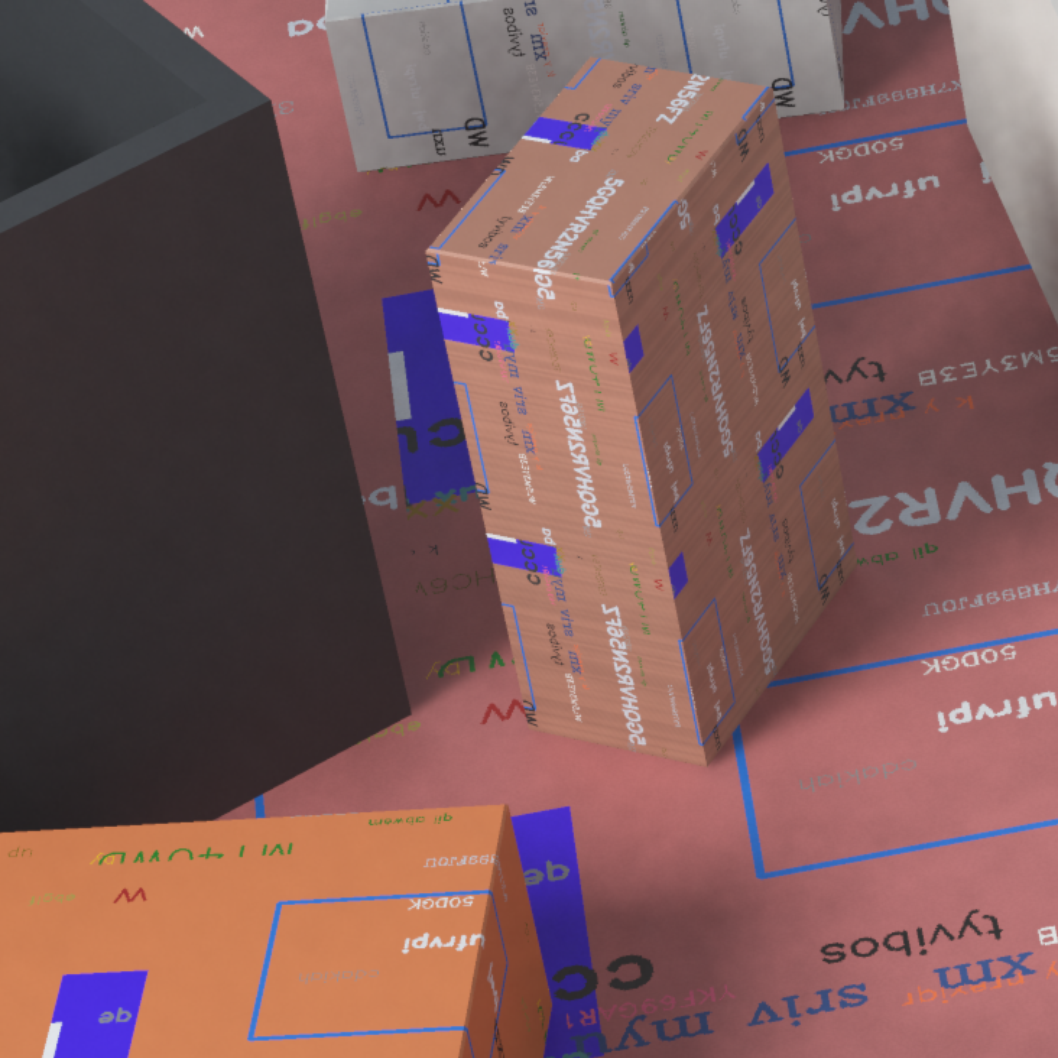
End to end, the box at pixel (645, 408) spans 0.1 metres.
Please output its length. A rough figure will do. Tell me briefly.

You said it's 0.1 metres.

